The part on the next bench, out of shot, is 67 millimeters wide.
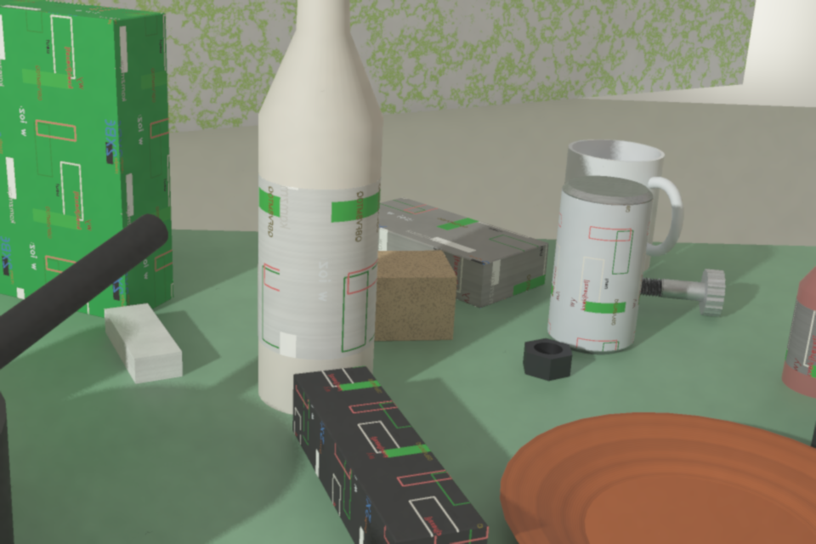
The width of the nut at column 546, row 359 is 33 millimeters.
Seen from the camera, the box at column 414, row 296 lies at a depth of 776 millimeters.
